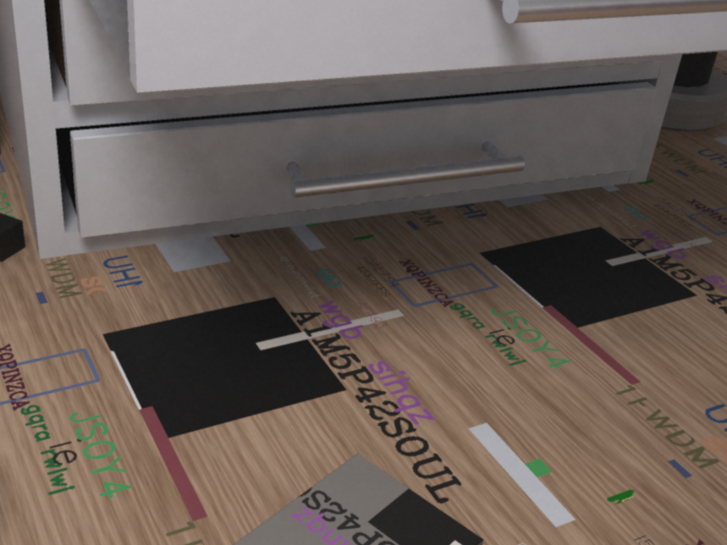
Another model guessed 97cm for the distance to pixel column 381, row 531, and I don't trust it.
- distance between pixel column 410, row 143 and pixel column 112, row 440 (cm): 30
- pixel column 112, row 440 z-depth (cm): 46
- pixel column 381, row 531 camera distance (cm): 39
